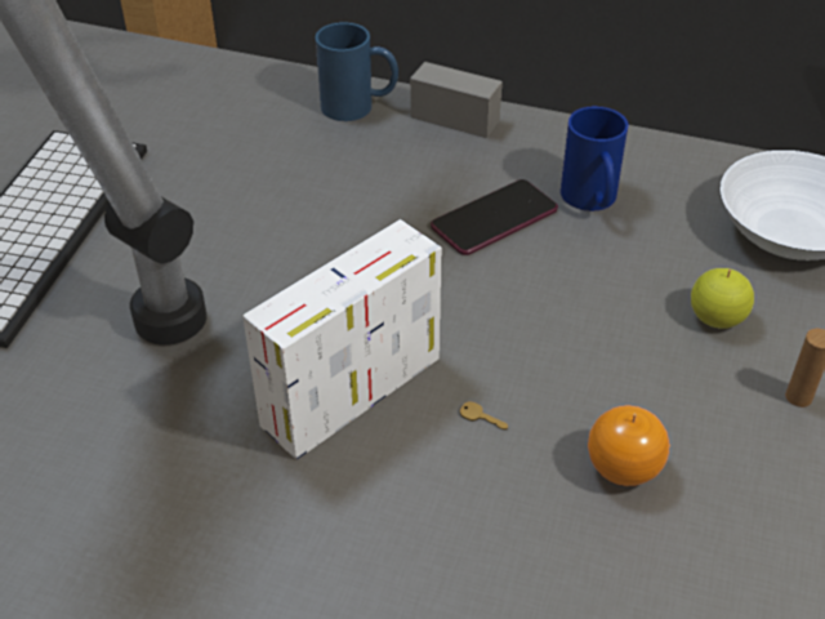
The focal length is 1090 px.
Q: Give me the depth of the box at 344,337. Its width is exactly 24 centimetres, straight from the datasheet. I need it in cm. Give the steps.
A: True size ≈ 24.0 cm, as given
Endpoints: (255, 398), (440, 266)
Apparent size = √((440 − 255)² + (398 − 266)²) = 227 px
Depth = focal length × true size / apparent size = 1090 × 24.0 / 227 = 115.2 cm
